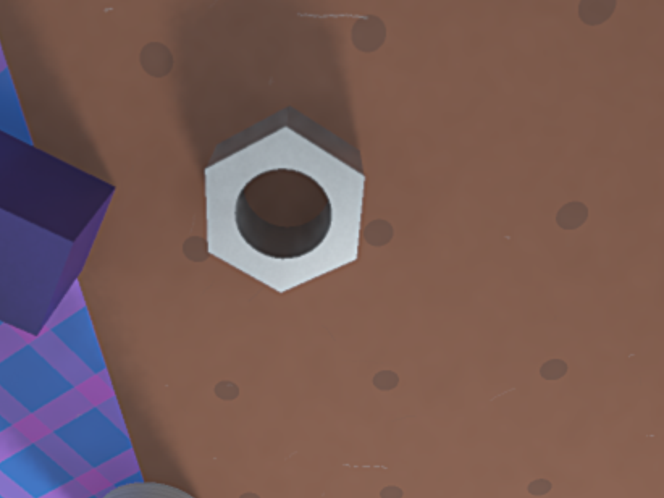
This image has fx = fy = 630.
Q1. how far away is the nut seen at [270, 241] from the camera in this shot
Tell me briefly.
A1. Relative to the camera, the nut seen at [270, 241] sits at a depth of 0.172 metres.

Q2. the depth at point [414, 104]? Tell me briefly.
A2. Relative to the camera, point [414, 104] sits at a depth of 0.169 metres.

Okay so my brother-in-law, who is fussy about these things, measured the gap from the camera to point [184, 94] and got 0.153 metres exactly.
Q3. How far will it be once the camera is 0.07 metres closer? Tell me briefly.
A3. That comes to 0.083 metres.

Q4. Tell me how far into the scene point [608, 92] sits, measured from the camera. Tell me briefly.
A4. The distance from the camera to point [608, 92] is 0.155 metres.

